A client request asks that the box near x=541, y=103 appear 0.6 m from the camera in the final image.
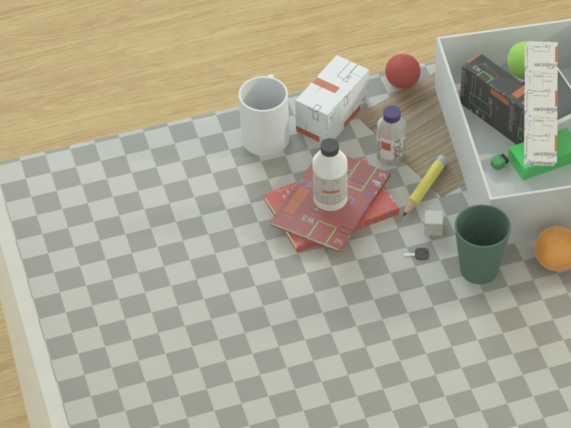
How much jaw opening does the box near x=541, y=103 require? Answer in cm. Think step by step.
Depth ≈ 310.0 cm
Endpoints: (525, 103), (557, 103)
Size in the image = 557 - 525 = 32 px
Focal length ≈ 1890 px
Actual size = depth · size in the image / focal length = 310.0 · 32 / 1890 = 5.2 cm
